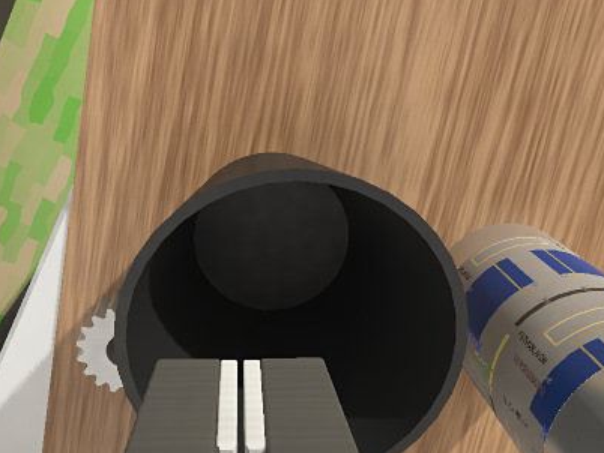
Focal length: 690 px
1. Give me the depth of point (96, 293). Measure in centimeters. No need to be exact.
25 cm, roughly.
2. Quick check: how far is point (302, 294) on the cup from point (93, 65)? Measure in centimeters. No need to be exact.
About 11 cm apart.
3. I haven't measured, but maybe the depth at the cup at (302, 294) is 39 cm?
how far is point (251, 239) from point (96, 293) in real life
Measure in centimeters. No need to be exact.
Approximately 6 cm.
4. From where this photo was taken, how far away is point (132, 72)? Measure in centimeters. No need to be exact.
That's 23 cm.
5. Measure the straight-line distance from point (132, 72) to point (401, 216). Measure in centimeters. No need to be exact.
Just about 11 cm.
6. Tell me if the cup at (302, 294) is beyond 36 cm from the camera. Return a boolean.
false
